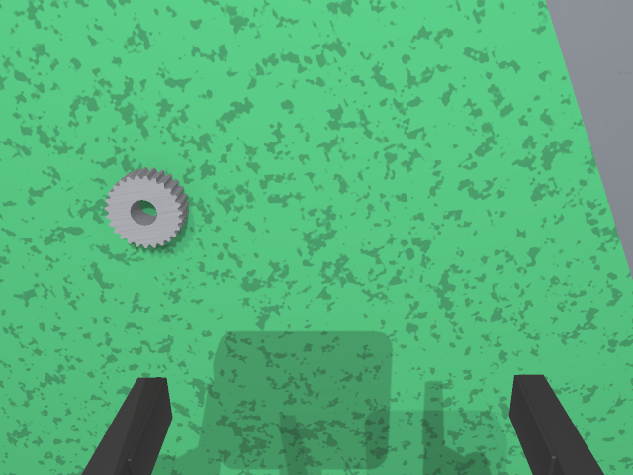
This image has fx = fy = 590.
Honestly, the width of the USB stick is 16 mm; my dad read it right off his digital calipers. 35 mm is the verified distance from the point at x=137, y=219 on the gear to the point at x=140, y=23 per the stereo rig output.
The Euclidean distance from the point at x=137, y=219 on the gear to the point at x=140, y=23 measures 35 mm.
